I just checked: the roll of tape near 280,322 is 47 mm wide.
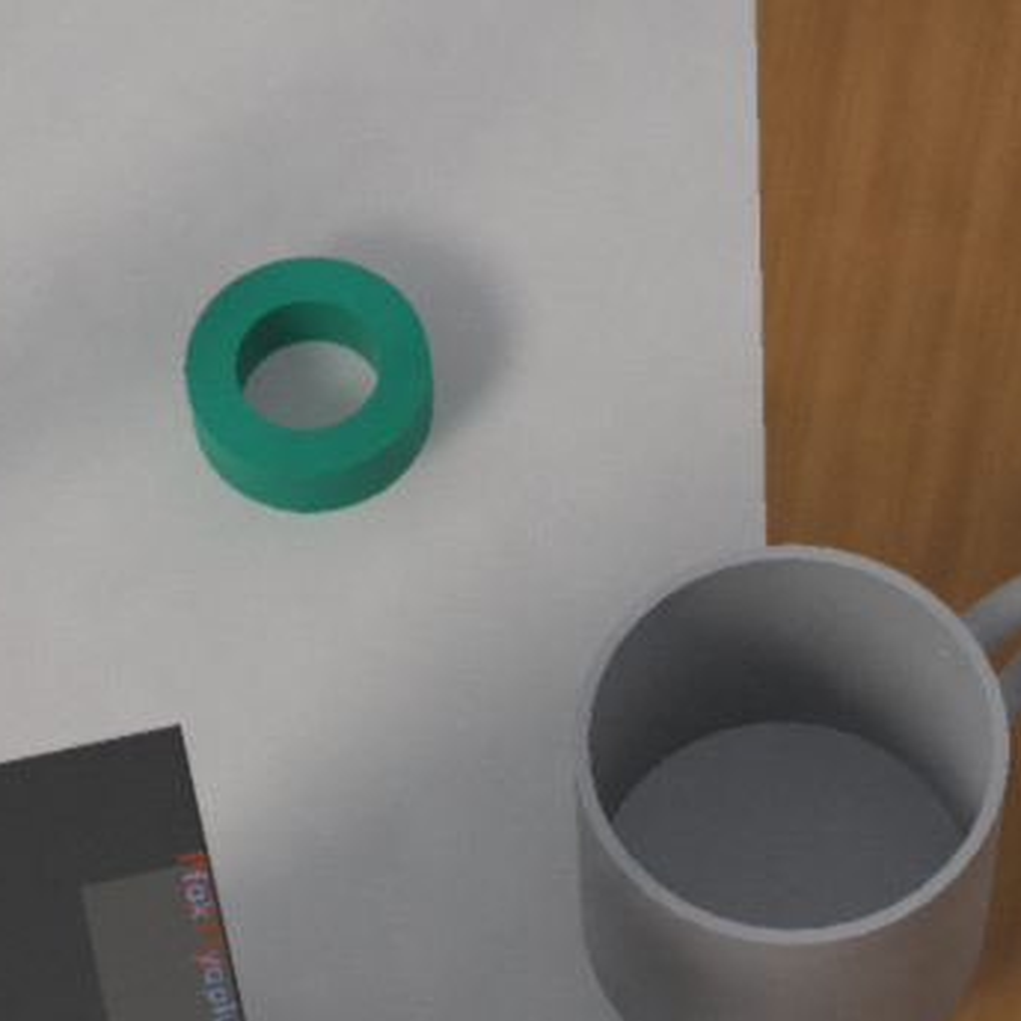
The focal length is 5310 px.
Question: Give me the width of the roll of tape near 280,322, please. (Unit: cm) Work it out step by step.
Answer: True size = 4.7 cm (as stated)
So the width is 4.7 cm.
